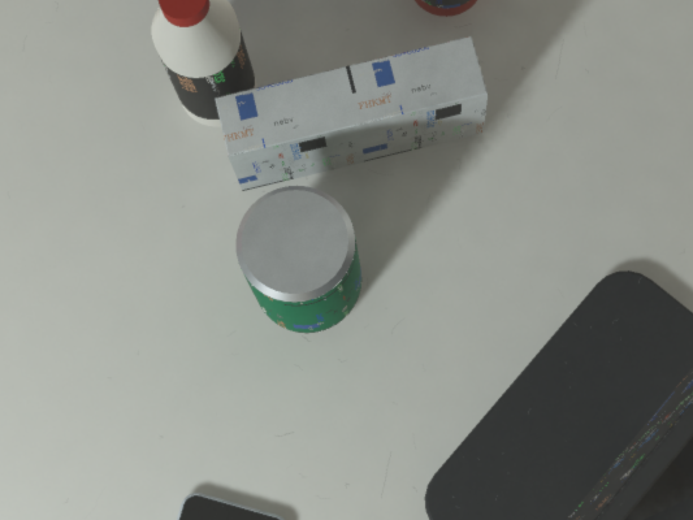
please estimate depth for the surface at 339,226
91 cm
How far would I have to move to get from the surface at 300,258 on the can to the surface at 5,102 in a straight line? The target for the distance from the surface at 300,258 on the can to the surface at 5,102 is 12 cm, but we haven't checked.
29 cm
